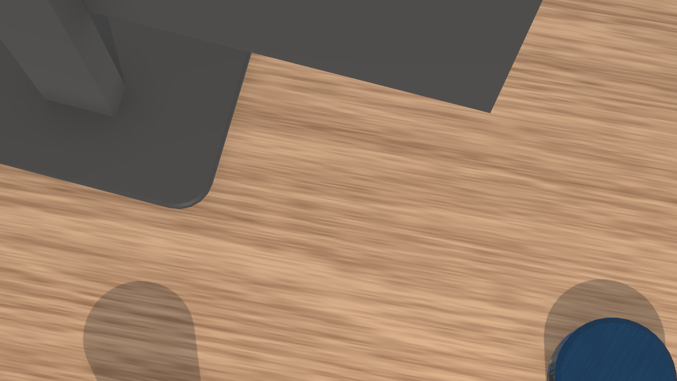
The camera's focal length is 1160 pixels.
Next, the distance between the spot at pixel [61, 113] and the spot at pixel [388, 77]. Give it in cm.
28.4 cm
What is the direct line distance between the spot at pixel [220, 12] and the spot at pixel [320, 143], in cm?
21.5 cm
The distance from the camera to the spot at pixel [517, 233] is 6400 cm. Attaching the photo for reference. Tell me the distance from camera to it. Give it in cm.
6400 cm can't be right. It looks like about 85.5 cm.
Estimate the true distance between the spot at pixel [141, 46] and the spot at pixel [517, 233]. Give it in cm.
31.4 cm
